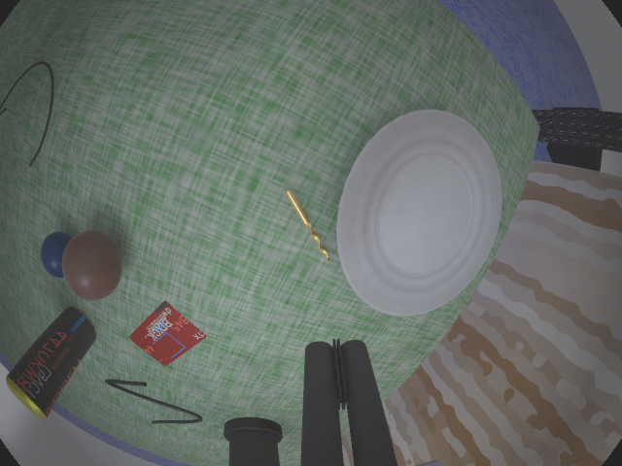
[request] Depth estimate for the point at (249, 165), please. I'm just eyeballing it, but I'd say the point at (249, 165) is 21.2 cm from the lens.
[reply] roughly 15.8 cm
